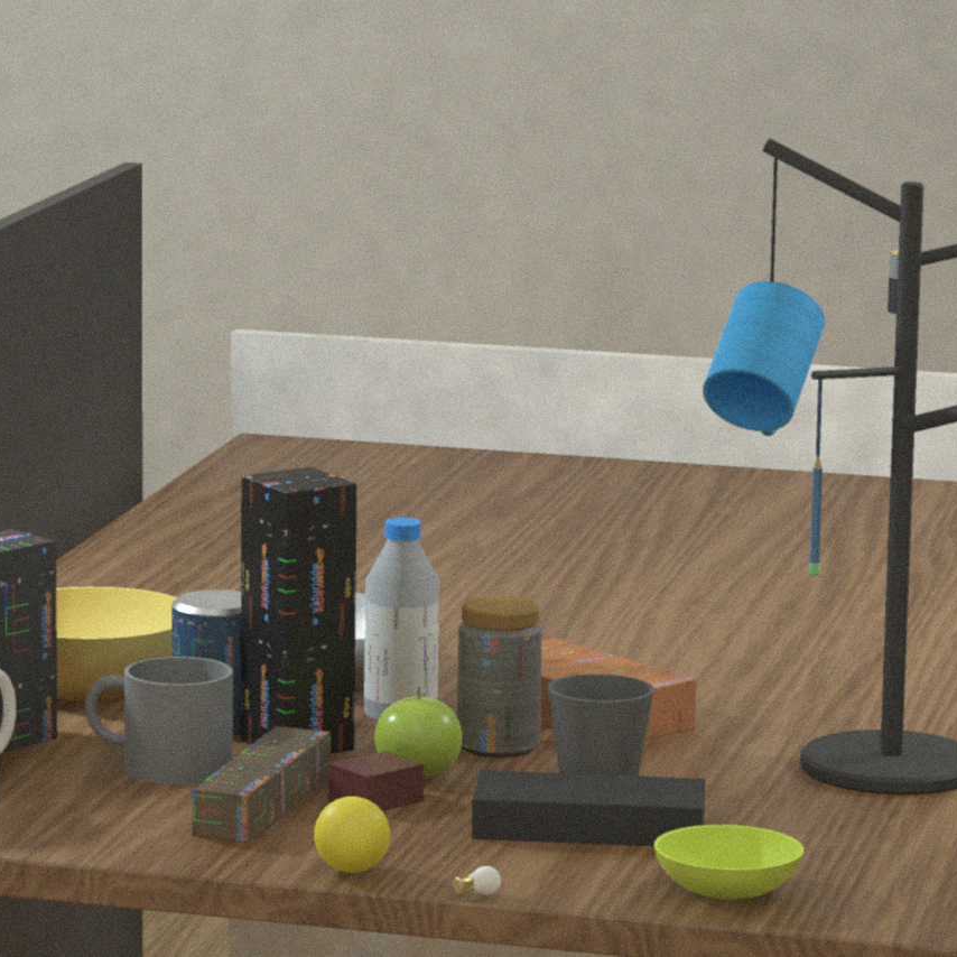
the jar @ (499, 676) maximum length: 13 centimeters
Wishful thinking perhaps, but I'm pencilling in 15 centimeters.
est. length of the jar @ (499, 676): 13 centimeters
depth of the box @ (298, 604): 363 centimeters
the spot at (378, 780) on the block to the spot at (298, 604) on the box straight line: 19 centimeters
